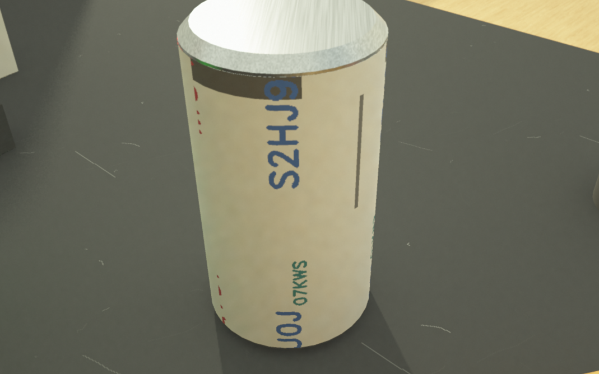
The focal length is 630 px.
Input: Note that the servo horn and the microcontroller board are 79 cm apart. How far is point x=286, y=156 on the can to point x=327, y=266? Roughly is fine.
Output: approx. 5 cm
